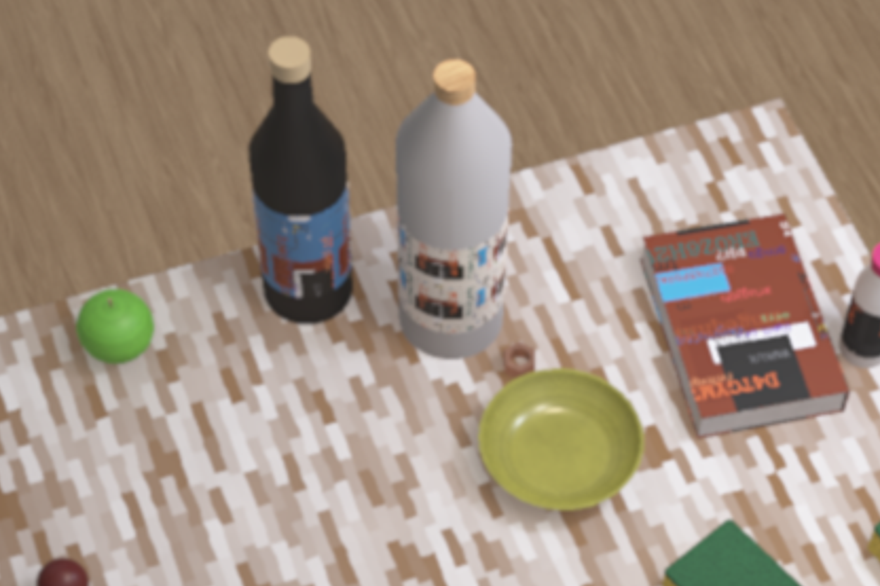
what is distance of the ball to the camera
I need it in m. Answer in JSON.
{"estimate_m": 1.7}

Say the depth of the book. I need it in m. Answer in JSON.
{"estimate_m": 1.88}

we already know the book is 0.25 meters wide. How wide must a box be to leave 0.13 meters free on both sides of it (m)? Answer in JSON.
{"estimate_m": 0.51}

